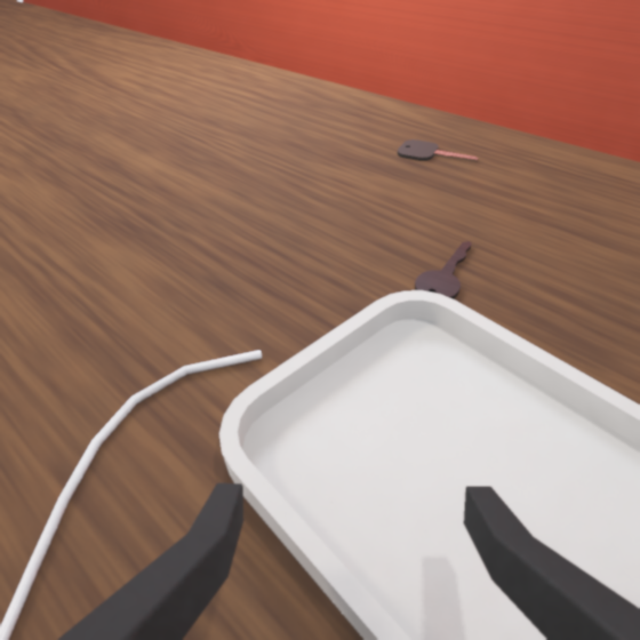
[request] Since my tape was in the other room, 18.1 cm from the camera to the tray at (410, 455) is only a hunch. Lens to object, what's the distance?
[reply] 19.1 cm
